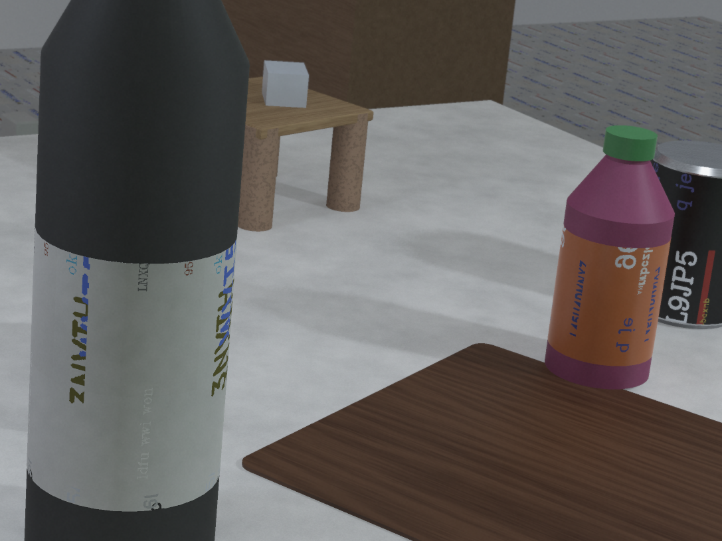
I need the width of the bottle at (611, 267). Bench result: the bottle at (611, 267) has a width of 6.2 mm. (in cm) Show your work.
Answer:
6.2 mm can't be right, so I'll go by the picture.
Distance from the camera ~ 102.2 cm
Edge pixels: (560, 248), (666, 264)
Size in pixels = sqrt((666 - 560)**2 + (264 - 248)**2) = 107 px
Focal length ~ 1740 px
Physical size = distance from the camera * size in pixels / focal length = 102.2 * 107 / 1740 = 6.3 cm
